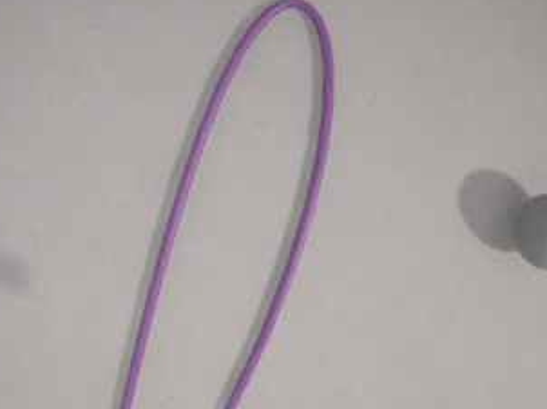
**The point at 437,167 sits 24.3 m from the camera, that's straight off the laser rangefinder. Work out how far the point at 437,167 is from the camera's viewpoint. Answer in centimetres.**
About 24.3cm, going by the photo. Is 24.3 m a typo?

